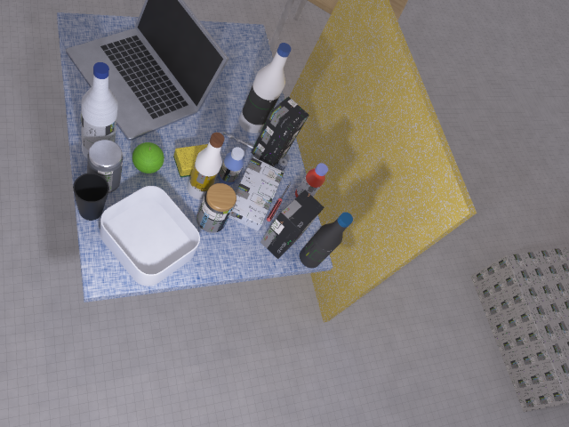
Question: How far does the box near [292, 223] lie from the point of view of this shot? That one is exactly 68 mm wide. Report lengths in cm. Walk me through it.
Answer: True span = 6.8 cm (as stated)
Edge pixels: (280, 213), (301, 234)
Span in the image = √((301 − 280)² + (234 − 213)²) = 30 px
Focal length ≈ 540 px
Depth = focal length × true span ÷ span in the image = 540 × 6.8 ÷ 30 = 122.4 cm
